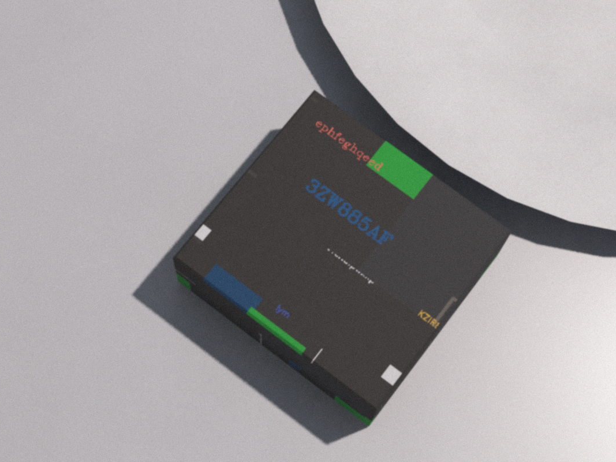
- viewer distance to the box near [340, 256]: 0.392 m
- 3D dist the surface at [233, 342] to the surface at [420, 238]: 0.069 m
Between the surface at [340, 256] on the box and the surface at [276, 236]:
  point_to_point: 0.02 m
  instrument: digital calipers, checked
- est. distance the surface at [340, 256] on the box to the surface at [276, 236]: 0.02 m
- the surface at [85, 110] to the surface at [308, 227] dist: 0.092 m
